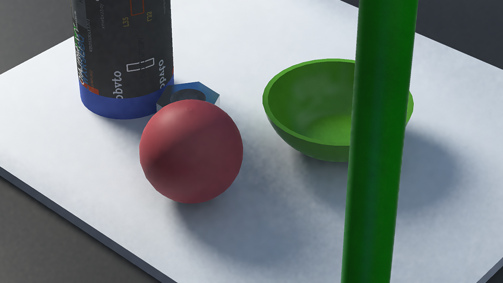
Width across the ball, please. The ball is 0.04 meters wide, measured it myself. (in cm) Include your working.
Real span: about 4.0 cm (your figure)
There's nothing to calculate: the width is 4.0 cm.
